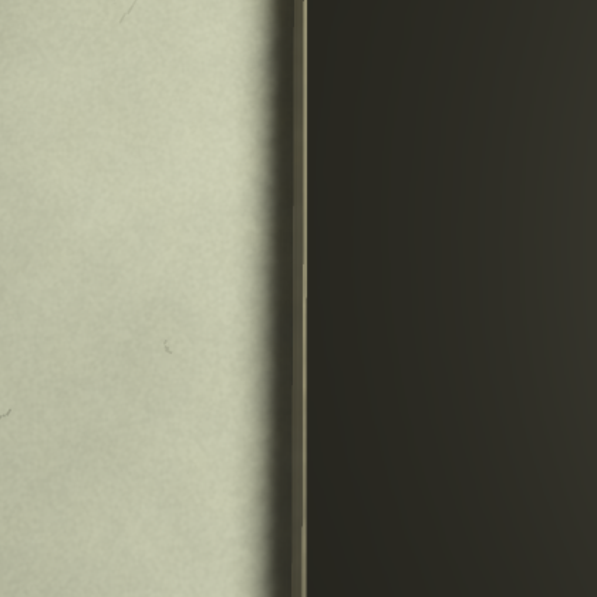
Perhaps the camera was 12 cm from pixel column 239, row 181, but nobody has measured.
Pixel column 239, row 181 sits 28 cm from the camera.
